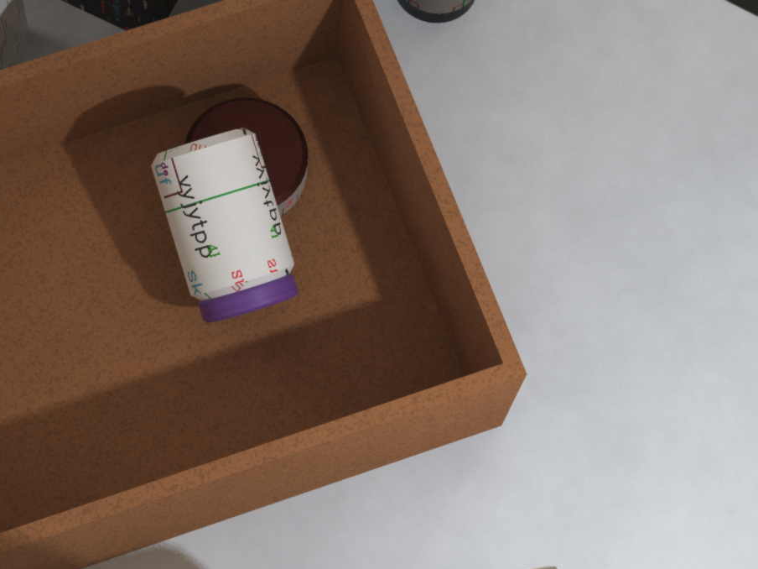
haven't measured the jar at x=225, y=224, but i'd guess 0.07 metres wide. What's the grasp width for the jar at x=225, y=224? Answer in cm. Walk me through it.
Depth ≈ 129.9 cm
Edge pixels: (174, 241), (277, 209)
Size in the image = √((277 − 174)² + (241 − 209)²) = 108 px
Focal length ≈ 2010 px
True size = depth × size in the image / focal length = 129.9 × 108 / 2010 = 7.0 cm
